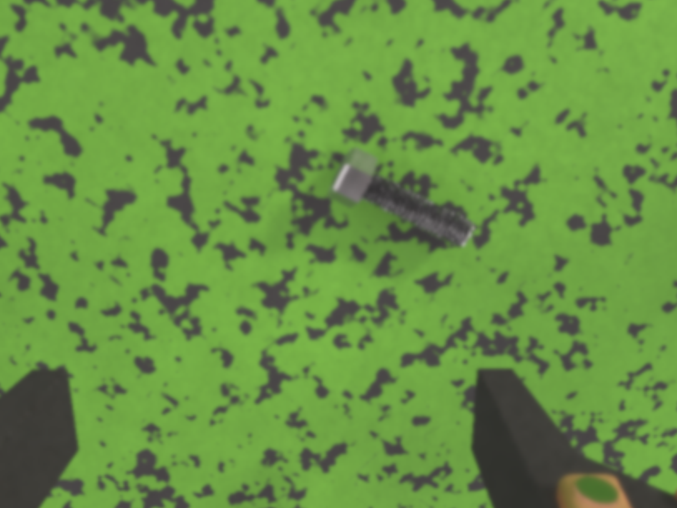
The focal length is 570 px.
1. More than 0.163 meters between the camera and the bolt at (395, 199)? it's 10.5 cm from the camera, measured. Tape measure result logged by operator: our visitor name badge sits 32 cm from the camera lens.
no
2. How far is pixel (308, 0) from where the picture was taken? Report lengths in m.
That's 0.099 meters.
